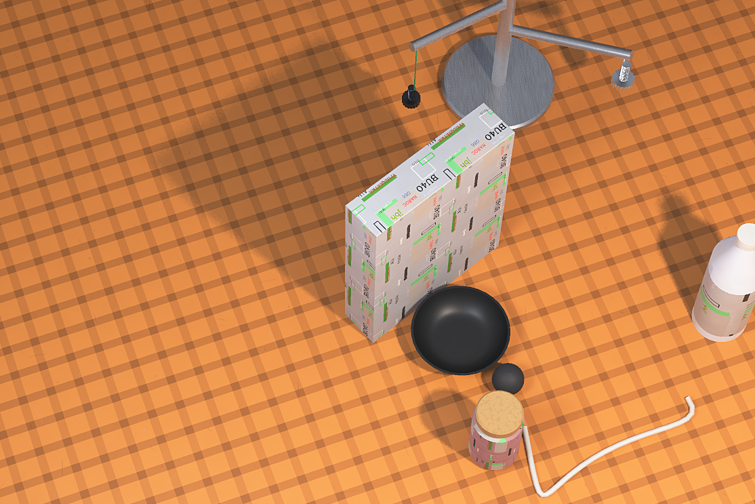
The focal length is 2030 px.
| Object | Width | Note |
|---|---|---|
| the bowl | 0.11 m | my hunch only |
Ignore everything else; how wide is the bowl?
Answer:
0.12 m
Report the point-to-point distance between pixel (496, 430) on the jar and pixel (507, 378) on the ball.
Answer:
0.13 m
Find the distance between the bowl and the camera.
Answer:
2.53 m
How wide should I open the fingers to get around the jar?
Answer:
0.06 m
